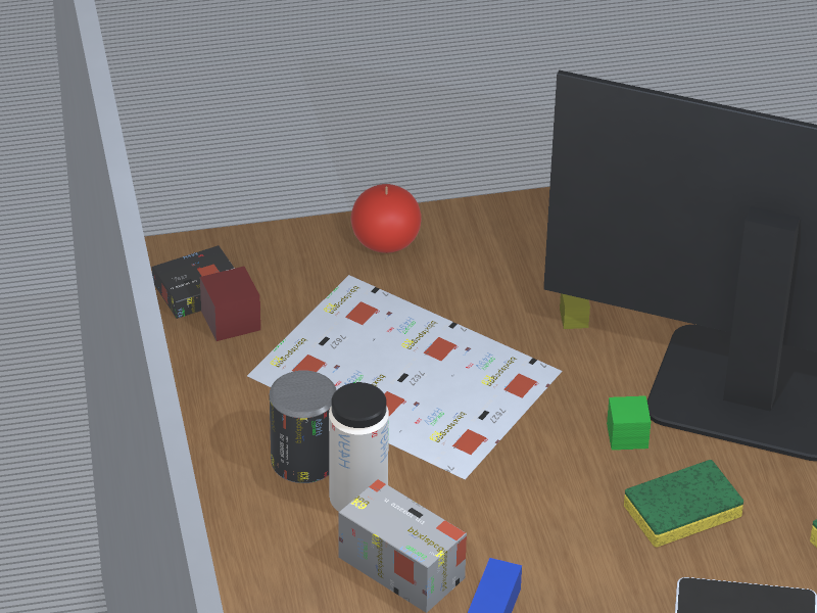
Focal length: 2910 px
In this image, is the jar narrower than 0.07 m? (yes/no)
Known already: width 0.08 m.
no
